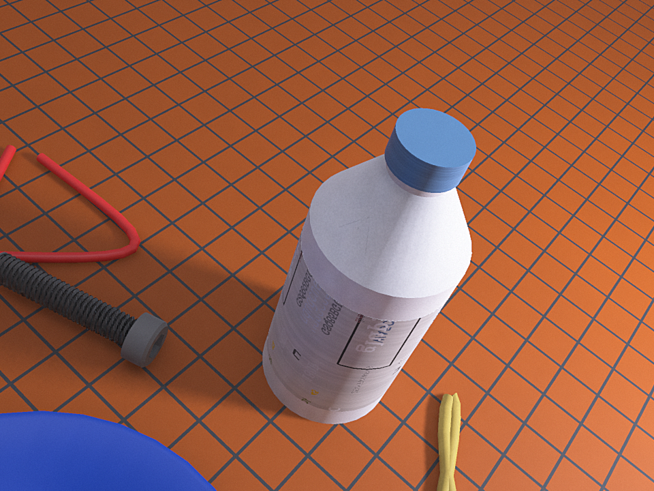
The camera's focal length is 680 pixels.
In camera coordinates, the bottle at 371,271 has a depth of 25.3 cm.
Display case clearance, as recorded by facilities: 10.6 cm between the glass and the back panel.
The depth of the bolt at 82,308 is 33.1 cm.
